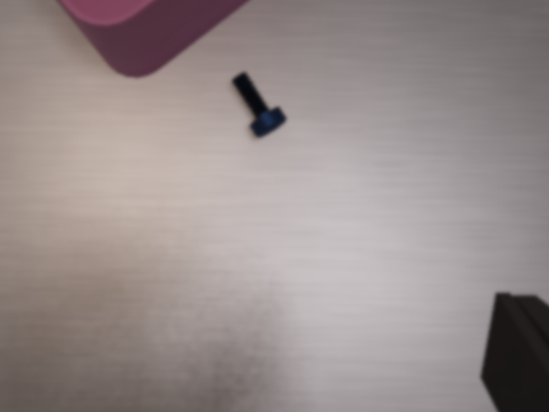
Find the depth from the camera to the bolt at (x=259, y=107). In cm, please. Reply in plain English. Its depth is about 32.8 cm.
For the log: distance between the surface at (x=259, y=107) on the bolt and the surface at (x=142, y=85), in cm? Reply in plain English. approx 6.6 cm
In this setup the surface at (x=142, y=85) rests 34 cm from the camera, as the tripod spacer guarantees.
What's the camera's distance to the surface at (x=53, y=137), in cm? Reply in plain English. The depth is 33.5 cm.
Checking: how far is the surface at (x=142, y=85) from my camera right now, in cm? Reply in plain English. Using the given value, 34 cm.
